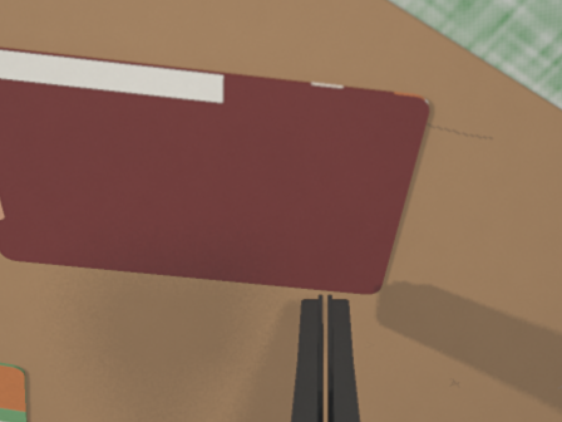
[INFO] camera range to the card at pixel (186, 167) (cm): 12.6
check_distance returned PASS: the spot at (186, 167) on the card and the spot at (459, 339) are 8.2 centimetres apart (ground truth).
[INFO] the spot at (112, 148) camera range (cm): 12.5
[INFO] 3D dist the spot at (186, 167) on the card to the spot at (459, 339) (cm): 8.2
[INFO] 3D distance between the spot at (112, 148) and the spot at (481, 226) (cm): 7.7
